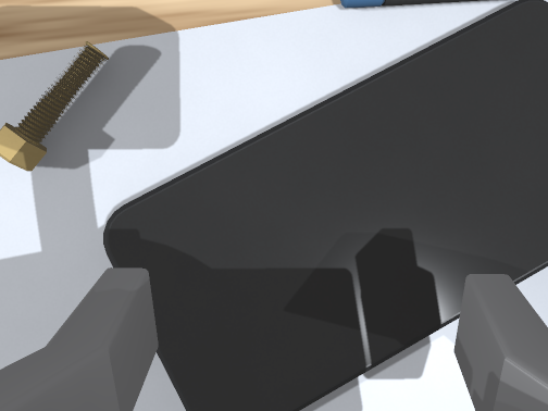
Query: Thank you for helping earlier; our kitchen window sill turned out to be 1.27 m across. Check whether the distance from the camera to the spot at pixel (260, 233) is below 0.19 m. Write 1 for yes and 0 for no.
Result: 1
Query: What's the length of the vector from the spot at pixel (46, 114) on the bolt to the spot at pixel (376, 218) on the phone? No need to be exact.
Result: 0.1 m
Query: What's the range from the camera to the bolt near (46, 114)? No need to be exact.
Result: 0.14 m
